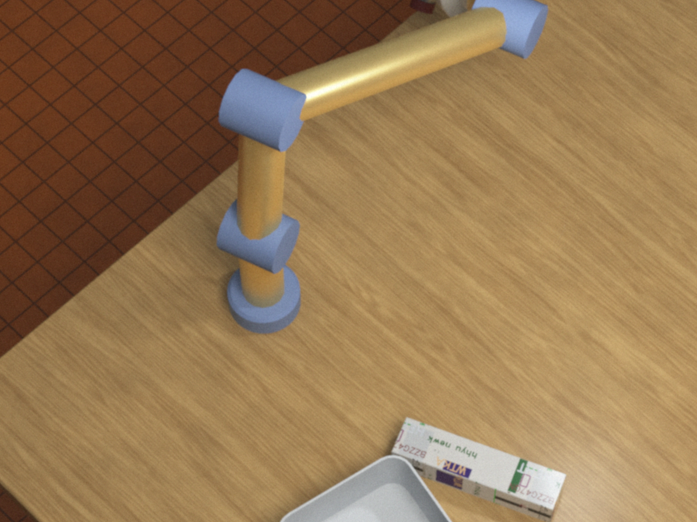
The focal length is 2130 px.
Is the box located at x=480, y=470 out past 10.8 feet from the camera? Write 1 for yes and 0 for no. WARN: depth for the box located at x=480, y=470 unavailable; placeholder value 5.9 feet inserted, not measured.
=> 0.
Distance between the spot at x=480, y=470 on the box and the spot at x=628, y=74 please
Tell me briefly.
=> Straight-line distance, the spot at x=480, y=470 on the box to the spot at x=628, y=74: 1.9 feet.
